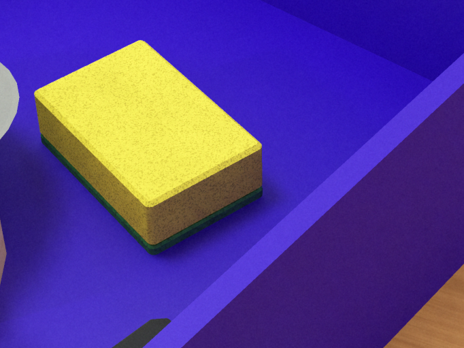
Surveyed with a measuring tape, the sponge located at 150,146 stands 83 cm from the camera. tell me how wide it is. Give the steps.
Depth ≈ 83.0 cm (as stated)
Endpoints: (94, 196), (201, 91)
Apparent size = √((201 - 94)² + (196 - 91)²) = 150 px
Focal length ≈ 1480 px
Actual size = depth · apparent size / focal length = 83.0 · 150 / 1480 = 8.4 cm
